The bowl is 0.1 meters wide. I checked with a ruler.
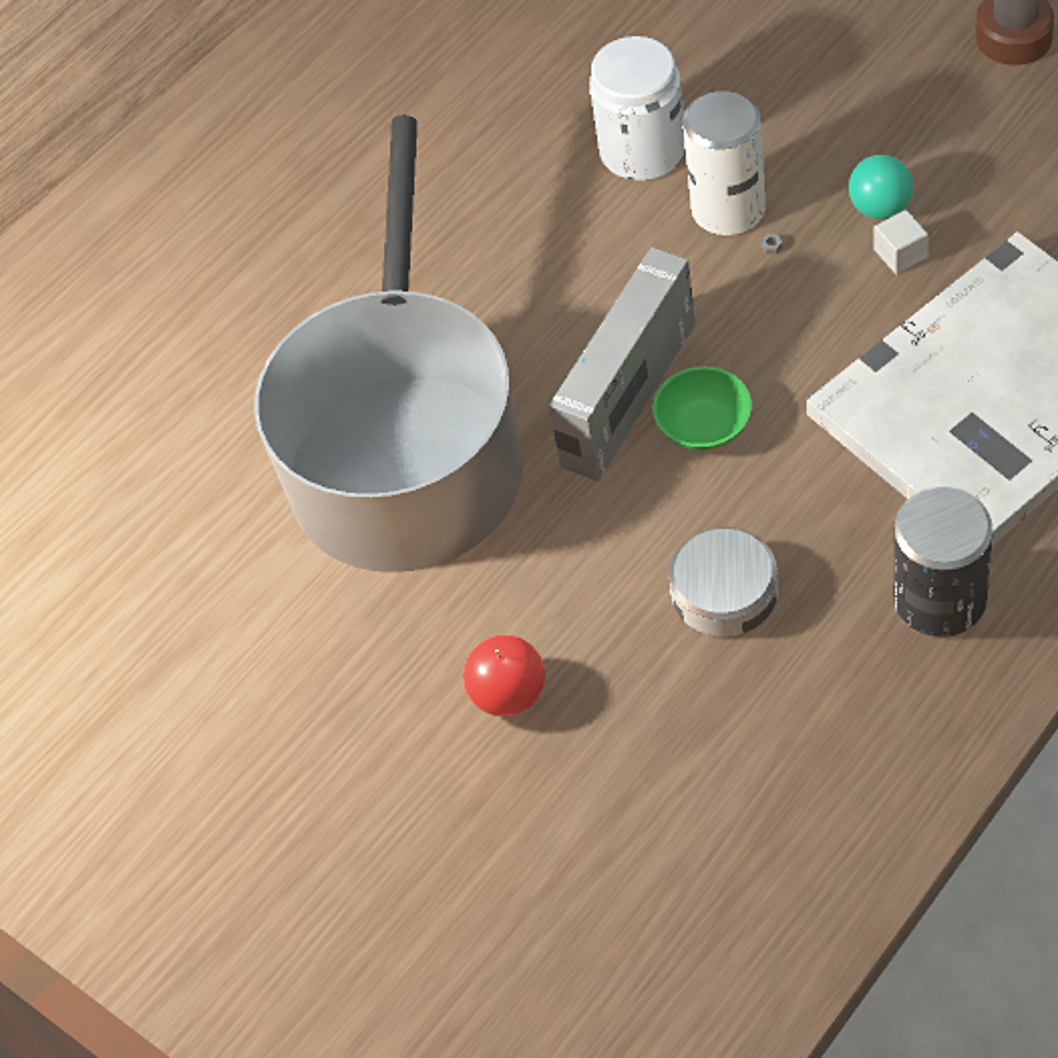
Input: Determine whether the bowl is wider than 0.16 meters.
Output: nope
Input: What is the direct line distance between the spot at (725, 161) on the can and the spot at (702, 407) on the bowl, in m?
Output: ~0.27 meters
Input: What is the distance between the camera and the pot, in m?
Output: ~2.5 meters
